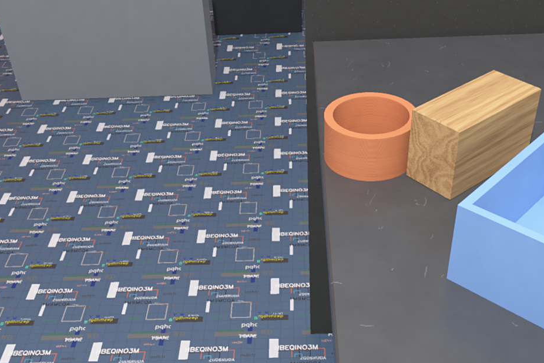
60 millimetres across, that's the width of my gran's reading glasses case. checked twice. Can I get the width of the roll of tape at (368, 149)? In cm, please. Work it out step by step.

Depth ≈ 66.8 cm
Endpoints: (324, 130), (408, 141)
Size in the image = √((408 - 324)² + (141 - 130)²) = 85 px
Focal length ≈ 690 px
Actual size = depth · size in the image / focal length = 66.8 · 85 / 690 = 8.2 cm
